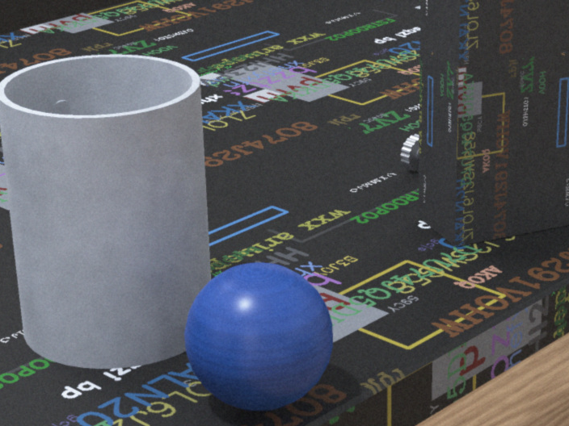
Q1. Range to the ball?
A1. 57 cm from the camera.

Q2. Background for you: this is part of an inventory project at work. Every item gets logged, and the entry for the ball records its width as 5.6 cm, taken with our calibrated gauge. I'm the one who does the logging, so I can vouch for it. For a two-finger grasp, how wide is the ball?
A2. Based on your figure, 5.6 cm.

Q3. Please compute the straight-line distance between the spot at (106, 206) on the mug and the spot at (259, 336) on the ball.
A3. I get 8.7 cm.

